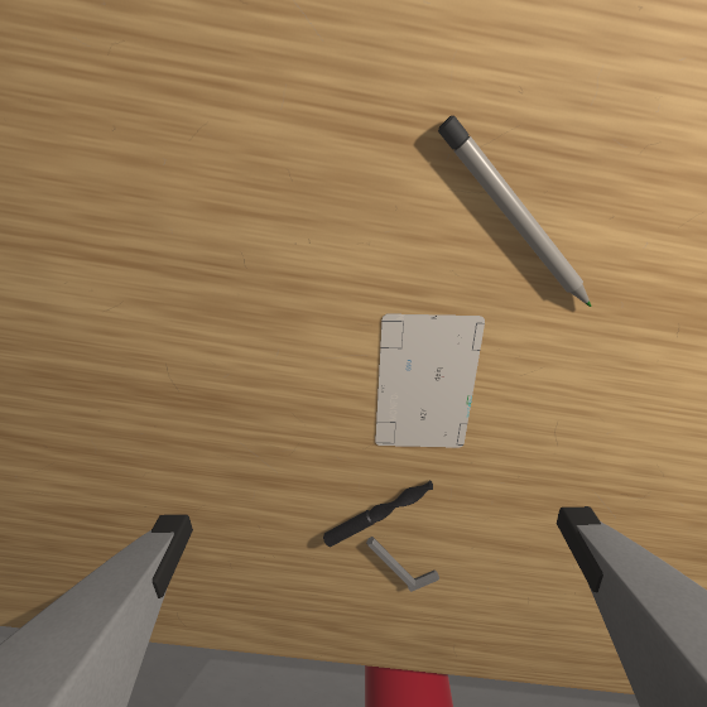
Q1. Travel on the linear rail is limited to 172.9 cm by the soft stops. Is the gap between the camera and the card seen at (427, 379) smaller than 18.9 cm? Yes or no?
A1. No.

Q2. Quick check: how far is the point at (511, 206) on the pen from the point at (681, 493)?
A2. Around 22.7 cm.

